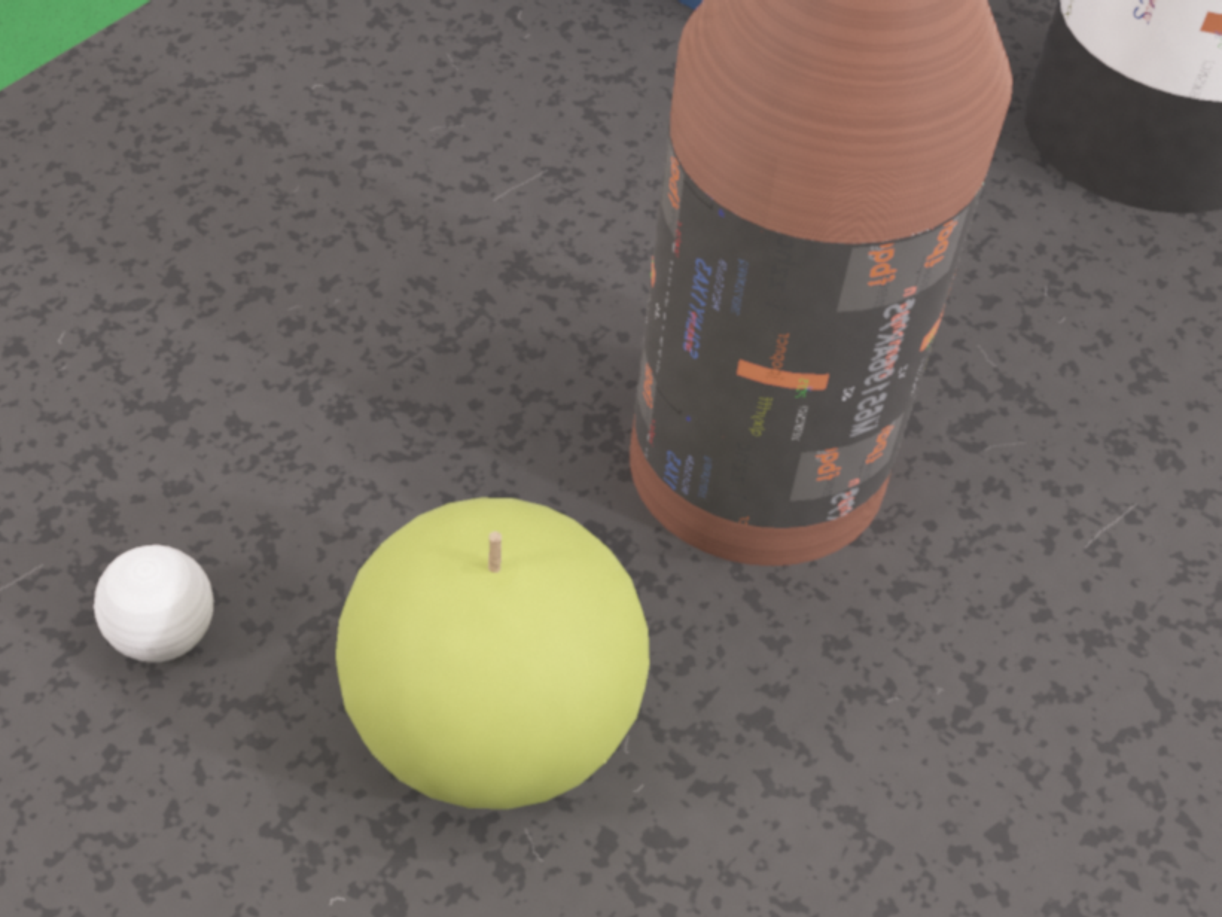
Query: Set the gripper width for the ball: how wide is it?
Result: ~0.025 m.
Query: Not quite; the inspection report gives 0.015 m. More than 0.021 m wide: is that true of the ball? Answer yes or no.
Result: No.
